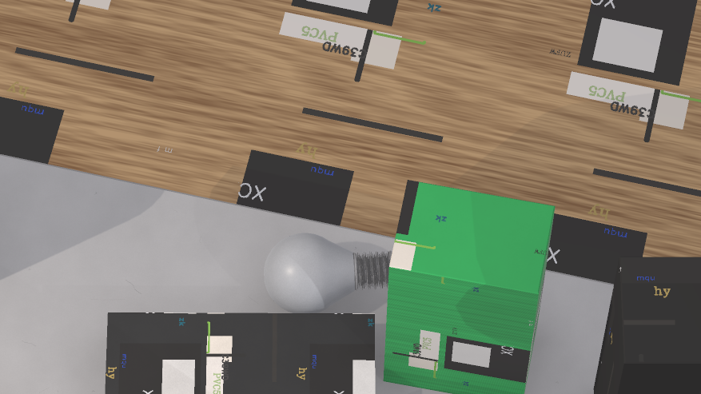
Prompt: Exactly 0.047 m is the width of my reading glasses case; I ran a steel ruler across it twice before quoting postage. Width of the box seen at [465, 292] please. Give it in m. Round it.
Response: ~0.1 m.

